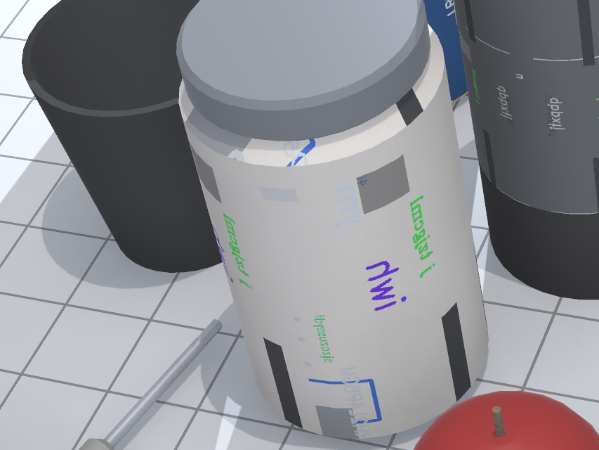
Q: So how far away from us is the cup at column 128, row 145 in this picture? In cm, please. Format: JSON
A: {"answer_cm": 67}
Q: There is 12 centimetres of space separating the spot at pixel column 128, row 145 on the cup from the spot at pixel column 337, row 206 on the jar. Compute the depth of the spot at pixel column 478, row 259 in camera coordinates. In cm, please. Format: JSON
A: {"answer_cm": 71}
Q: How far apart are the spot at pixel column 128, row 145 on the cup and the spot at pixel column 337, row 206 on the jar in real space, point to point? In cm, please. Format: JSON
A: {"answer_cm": 12}
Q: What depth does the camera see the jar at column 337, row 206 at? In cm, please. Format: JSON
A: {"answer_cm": 58}
